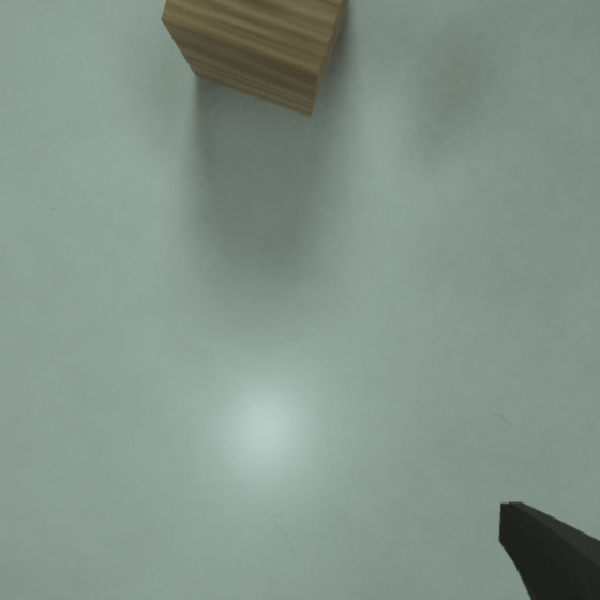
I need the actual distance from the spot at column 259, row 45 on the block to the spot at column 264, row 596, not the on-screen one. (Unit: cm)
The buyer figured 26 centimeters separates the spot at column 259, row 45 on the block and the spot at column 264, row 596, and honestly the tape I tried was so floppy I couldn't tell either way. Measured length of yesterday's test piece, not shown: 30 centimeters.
29.3 cm.
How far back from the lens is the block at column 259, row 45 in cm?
17.5 cm.
